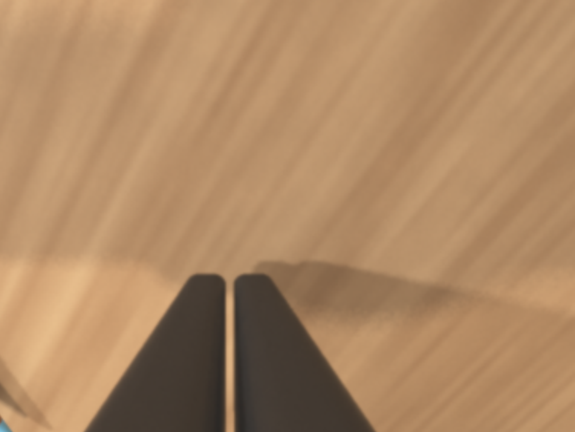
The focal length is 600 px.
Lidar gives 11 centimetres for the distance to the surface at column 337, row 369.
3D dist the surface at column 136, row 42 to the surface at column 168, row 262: 4 centimetres
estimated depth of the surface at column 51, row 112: 9 centimetres
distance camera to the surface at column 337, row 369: 11 centimetres
